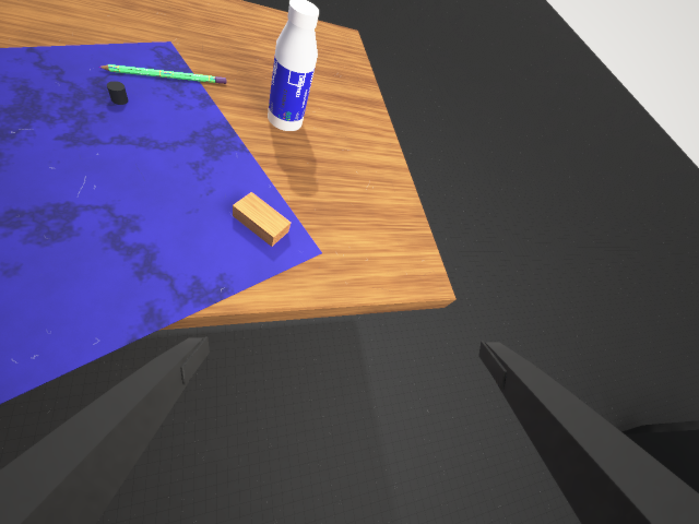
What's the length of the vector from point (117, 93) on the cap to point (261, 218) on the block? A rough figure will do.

22 centimetres.

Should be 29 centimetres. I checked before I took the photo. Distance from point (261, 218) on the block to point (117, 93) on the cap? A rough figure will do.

29 centimetres.

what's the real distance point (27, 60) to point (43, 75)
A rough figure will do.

4 centimetres.

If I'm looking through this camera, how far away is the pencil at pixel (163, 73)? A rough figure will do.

54 centimetres.

